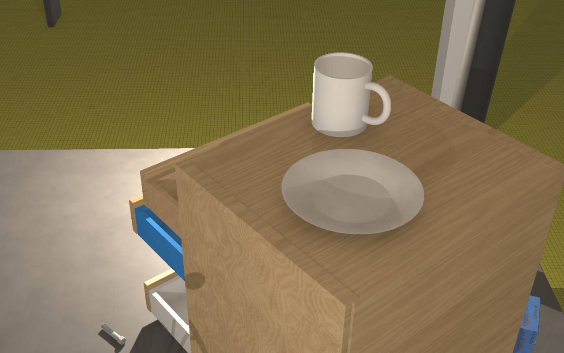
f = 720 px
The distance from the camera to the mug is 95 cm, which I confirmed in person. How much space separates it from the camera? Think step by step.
Distance from the camera = 95.0 cm (from the question)
No estimate is needed, so the answer is 95.0 cm.
